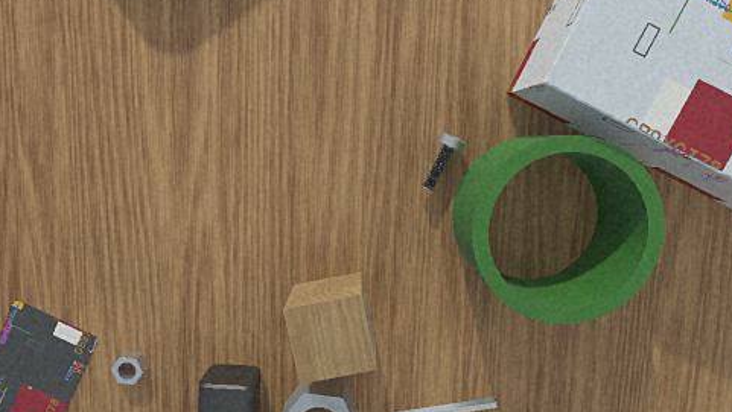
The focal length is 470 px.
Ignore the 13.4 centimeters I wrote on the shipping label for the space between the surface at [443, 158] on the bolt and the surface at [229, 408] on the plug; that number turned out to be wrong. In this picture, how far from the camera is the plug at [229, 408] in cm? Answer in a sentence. The z-distance from the camera to the plug at [229, 408] is 25.8 centimeters.
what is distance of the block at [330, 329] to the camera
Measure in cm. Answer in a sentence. The z-distance from the camera to the block at [330, 329] is 23.7 centimeters.
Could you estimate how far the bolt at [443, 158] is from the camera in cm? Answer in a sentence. Along the camera's viewing axis, the bolt at [443, 158] is 25.5 centimeters out.
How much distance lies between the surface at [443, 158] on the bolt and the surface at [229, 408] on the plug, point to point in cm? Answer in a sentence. The distance from the surface at [443, 158] on the bolt to the surface at [229, 408] on the plug is 18 centimeters.
